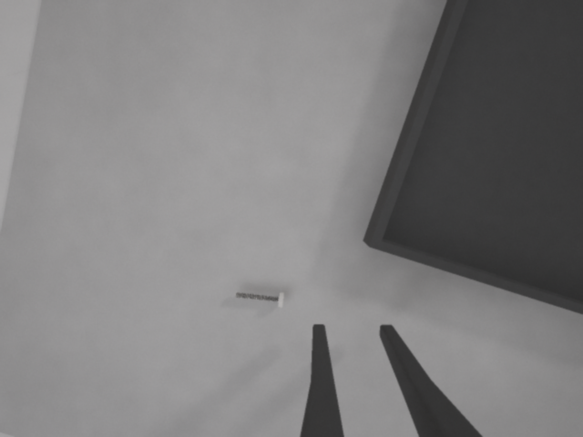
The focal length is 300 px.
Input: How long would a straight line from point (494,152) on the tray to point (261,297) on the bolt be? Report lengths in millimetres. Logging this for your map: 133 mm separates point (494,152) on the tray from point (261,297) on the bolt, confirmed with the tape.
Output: 133 mm.
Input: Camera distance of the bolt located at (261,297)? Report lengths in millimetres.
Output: 153 mm.
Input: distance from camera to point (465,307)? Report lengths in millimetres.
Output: 154 mm.
